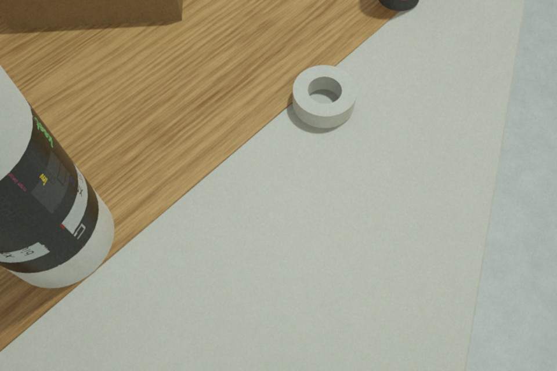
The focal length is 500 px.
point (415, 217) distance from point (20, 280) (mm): 333
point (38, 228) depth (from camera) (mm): 319
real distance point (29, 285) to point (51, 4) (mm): 285
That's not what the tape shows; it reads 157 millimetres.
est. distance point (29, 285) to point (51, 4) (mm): 157
